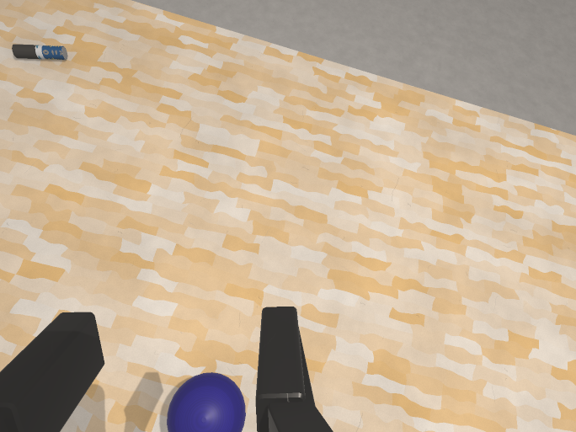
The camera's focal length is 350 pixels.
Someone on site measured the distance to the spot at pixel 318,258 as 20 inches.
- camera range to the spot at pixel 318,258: 20 inches.
